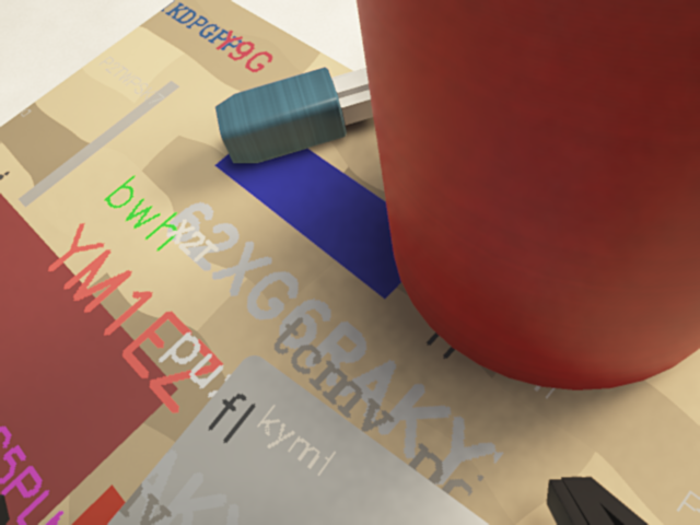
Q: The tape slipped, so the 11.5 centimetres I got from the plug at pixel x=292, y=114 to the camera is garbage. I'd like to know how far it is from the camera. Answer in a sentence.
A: Measured from the camera, the plug at pixel x=292, y=114 is 14.5 centimetres away.
